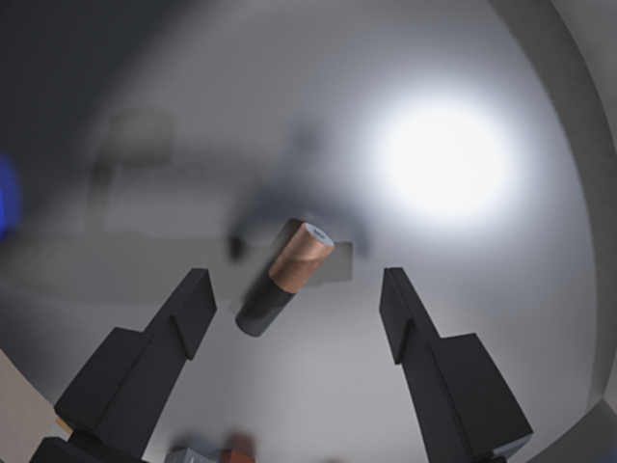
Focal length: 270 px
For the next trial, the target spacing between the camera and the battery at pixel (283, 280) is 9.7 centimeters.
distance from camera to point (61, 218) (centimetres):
13
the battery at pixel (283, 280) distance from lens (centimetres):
12.1
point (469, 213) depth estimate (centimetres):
13
